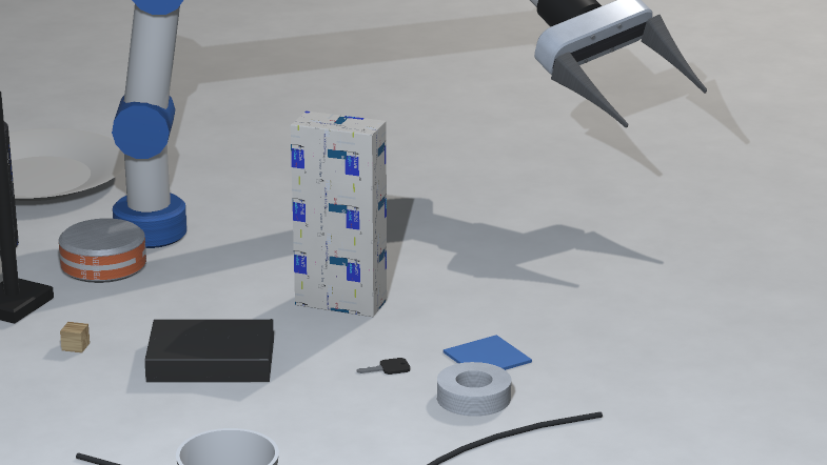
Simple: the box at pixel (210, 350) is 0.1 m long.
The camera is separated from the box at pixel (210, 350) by 1.8 m.
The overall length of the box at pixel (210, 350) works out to 0.1 m.
